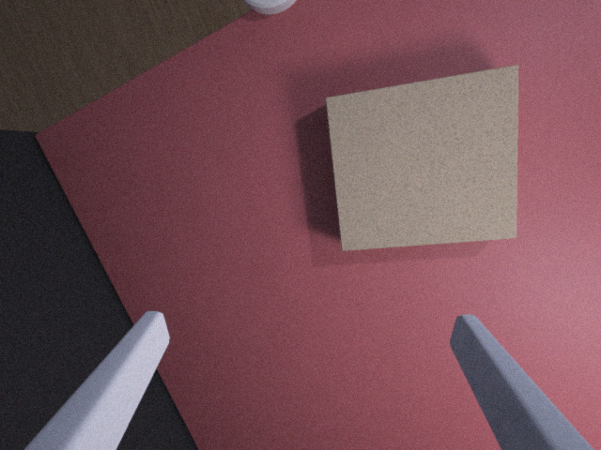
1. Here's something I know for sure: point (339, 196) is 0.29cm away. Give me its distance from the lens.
Roughly 36.9cm. The 0.29cm figure must have the wrong number or unit.
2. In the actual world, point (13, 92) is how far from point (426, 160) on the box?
153.9cm
